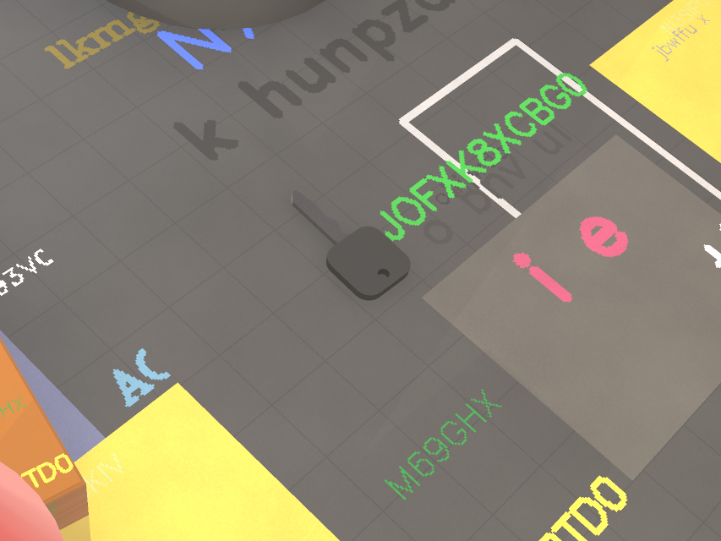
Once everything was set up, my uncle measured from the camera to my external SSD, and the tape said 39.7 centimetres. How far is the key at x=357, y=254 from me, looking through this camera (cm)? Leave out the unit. 39.3
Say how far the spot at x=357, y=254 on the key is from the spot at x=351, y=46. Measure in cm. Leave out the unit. 10
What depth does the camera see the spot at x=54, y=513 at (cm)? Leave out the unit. 27.8
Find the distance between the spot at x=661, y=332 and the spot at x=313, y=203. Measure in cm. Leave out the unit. 12.6
